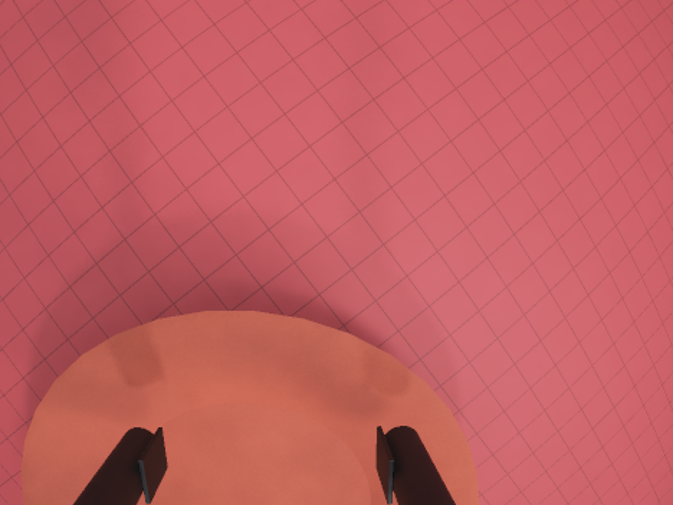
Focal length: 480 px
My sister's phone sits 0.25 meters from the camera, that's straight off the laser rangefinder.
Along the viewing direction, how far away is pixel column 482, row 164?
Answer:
0.16 meters
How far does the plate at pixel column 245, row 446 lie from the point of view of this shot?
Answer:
0.155 meters
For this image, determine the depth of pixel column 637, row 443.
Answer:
0.181 meters
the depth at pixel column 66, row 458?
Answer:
0.136 meters
